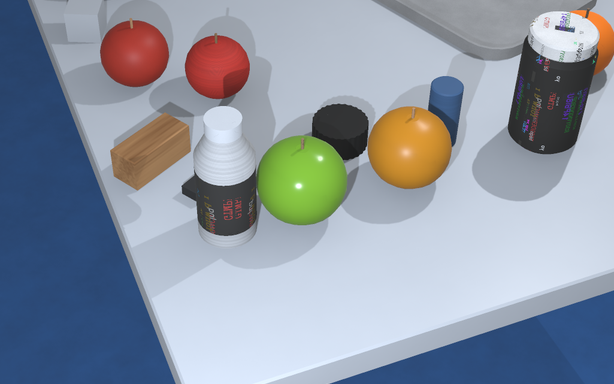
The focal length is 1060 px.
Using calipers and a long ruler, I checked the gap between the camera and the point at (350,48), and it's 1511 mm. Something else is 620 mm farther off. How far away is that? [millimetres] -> 2131
